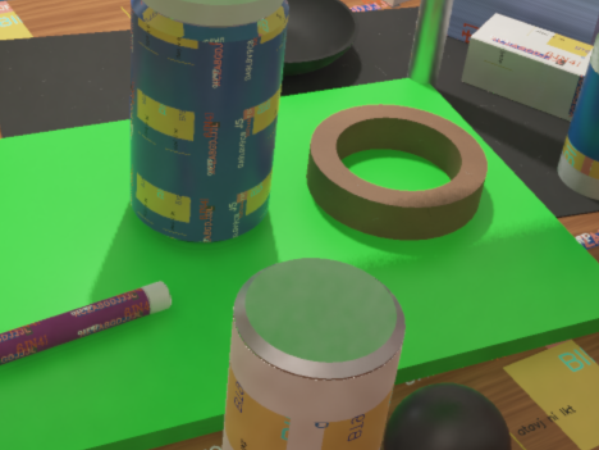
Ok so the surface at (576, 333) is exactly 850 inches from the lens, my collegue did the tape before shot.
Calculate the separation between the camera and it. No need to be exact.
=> 850 inches can't be right. It looks like about 23 inches.
